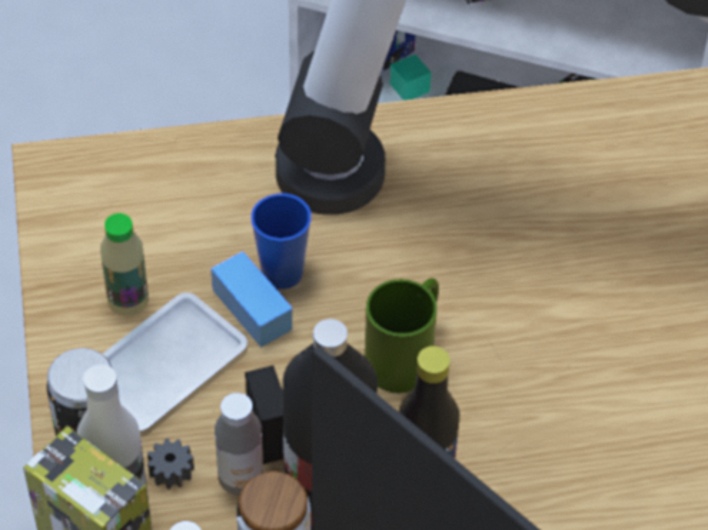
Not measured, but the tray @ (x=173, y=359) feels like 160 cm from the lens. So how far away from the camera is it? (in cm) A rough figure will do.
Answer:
roughly 207 cm
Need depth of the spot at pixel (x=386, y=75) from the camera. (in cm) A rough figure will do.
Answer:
roughly 353 cm
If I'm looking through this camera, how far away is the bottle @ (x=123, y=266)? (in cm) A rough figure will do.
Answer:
roughly 204 cm
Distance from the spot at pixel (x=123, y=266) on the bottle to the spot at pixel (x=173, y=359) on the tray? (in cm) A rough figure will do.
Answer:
roughly 12 cm
